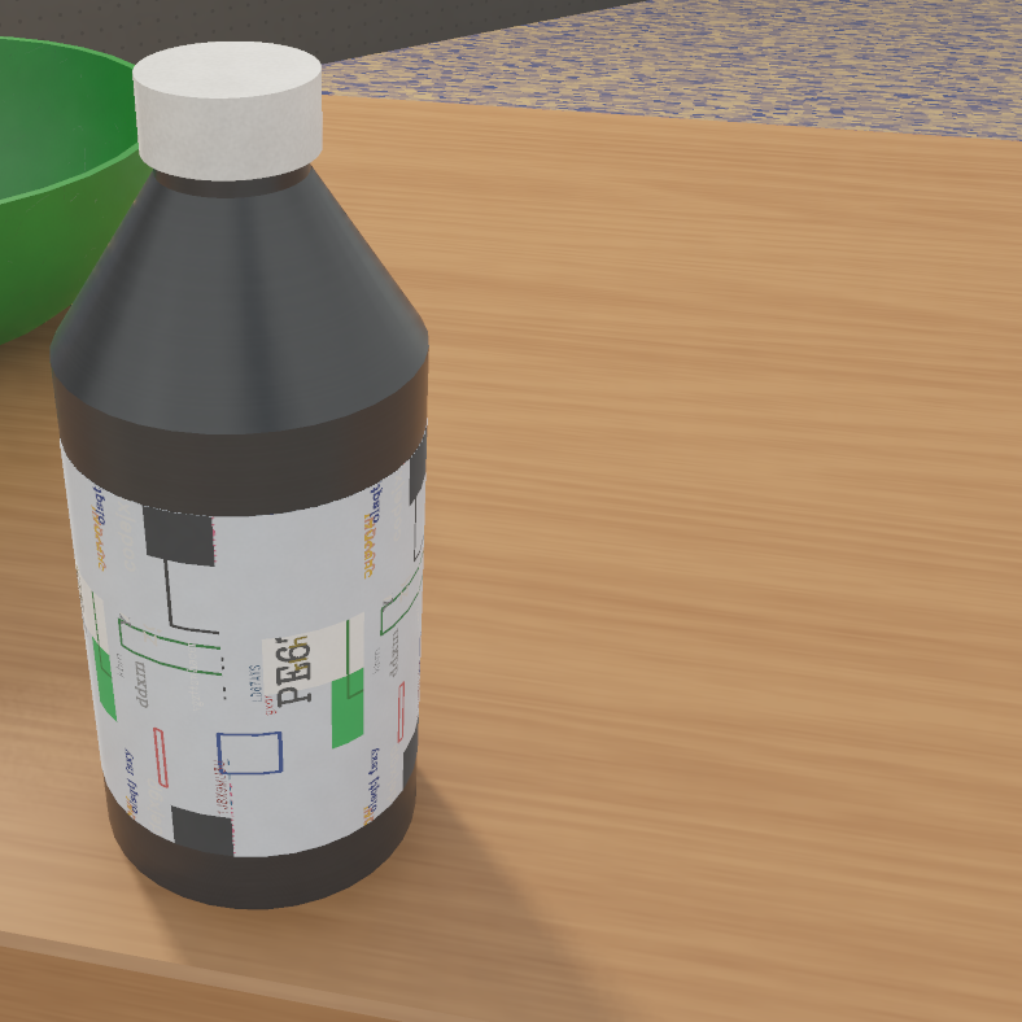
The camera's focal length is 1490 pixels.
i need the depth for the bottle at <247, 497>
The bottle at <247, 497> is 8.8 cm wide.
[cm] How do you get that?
Real size = 8.8 cm (as stated)
Opposite edges: (64, 475), (424, 475)
Size in pixels = 424 - 64 = 360 px
Depth = focal length * real size / size in pixels = 1490 * 8.8 / 360 = 36.4 cm
